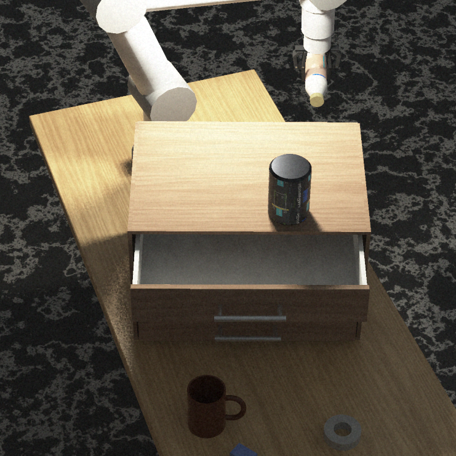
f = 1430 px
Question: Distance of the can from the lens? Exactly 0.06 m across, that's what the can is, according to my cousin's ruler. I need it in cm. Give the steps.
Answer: Actual size = 6.0 cm (as stated)
Edges: (268, 188), (310, 190)
Size in the image = sqrt((310 - 268)**2 + (190 - 188)**2) = 42 px
Depth = focal length * actual size / size in the image = 1430 * 6.0 / 42 = 204.3 cm
